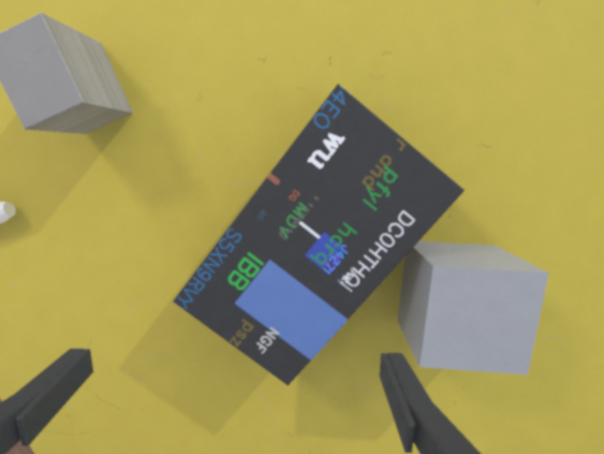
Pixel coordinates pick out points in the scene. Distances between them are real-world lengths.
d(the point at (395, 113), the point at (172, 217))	13 cm
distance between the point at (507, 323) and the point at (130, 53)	22 cm
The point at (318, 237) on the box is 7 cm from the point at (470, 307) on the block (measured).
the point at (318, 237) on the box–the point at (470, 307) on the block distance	7 cm
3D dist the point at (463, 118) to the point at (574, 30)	6 cm
